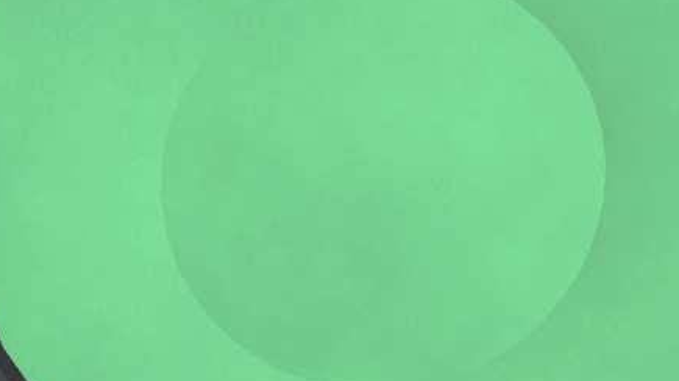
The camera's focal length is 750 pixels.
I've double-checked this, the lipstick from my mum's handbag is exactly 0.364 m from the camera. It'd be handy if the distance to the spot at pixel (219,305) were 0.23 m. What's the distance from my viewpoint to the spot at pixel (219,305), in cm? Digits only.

16.7

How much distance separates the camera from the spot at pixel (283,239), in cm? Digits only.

16.3

